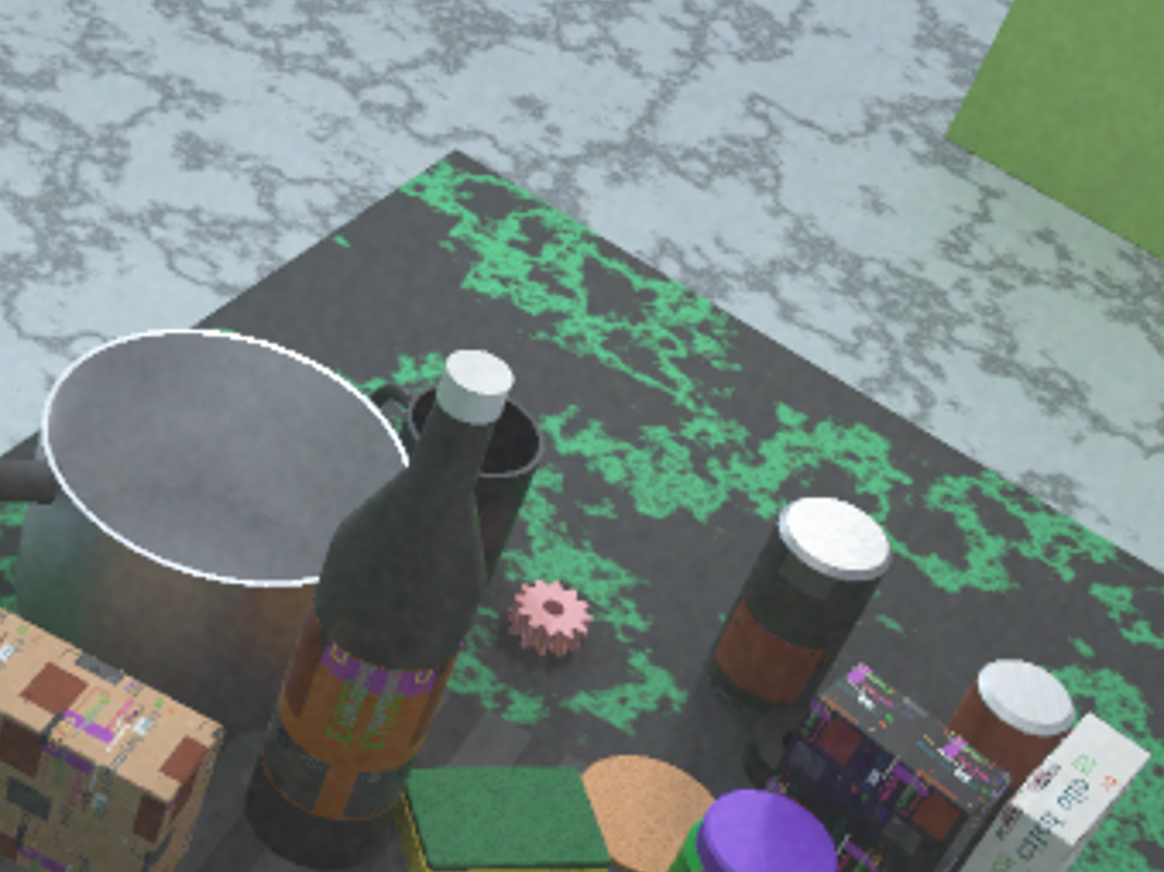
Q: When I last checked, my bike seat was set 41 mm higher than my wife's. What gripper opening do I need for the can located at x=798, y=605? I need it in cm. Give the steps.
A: Depth: about 135.7 cm
Endpoints: (745, 581), (845, 634)
Span in the image = sqrt((845 - 745)^2 + (634 - 581)^2) = 113 px
Focal length: about 2430 px
Physical span = depth * span in the image / focal length = 135.7 * 113 / 2430 = 6.3 cm
